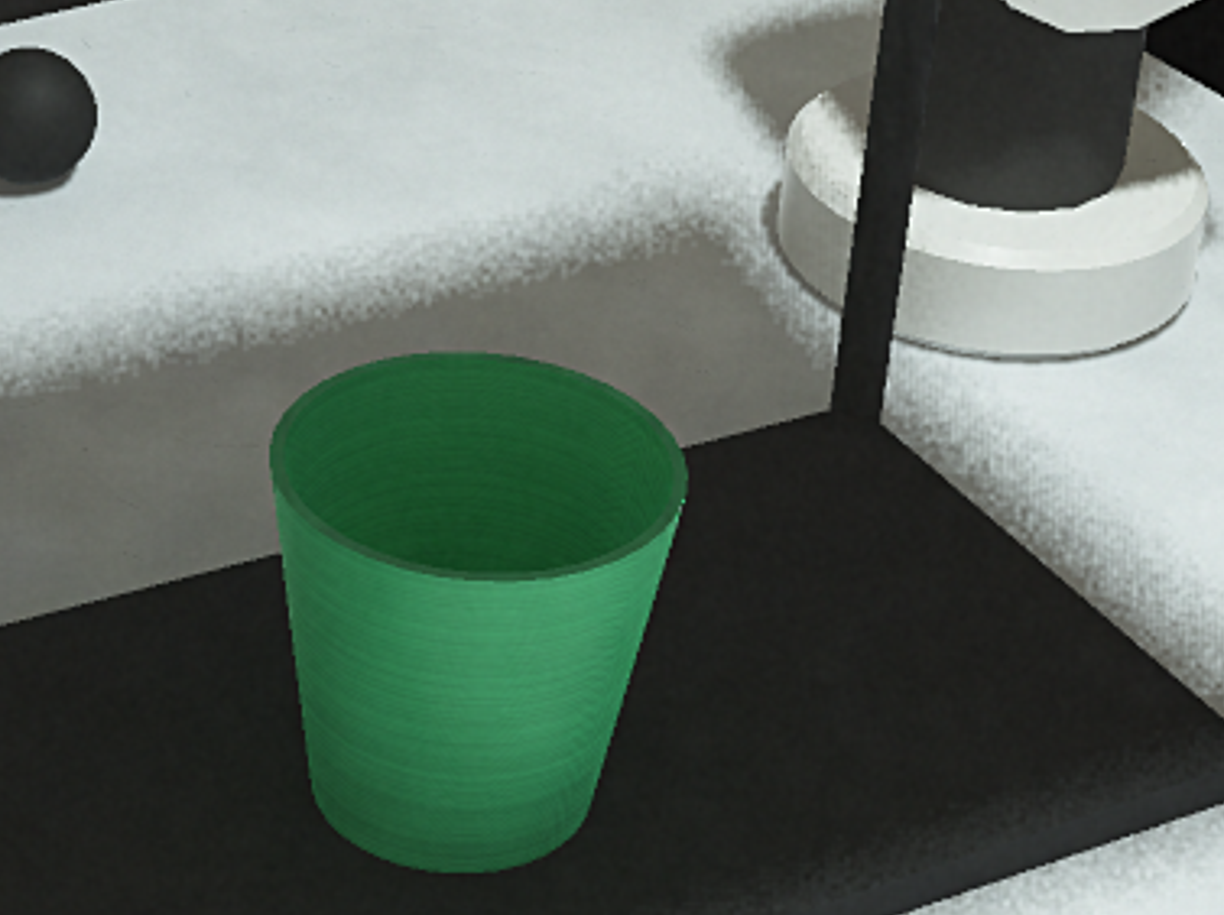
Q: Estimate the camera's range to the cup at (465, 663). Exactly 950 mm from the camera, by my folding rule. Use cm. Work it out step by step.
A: Depth = 95.0 cm, as given
So the depth is 95.0 cm.
